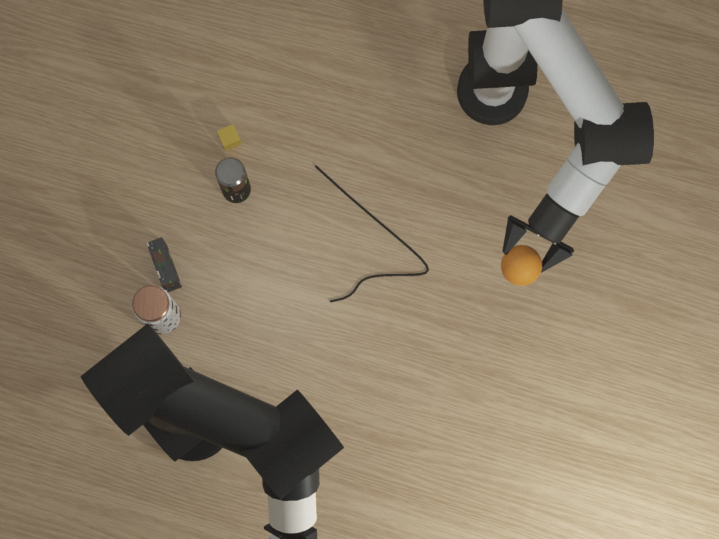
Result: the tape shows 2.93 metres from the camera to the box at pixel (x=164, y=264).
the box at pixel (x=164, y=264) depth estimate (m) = 2.93
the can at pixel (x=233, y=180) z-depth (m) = 2.88
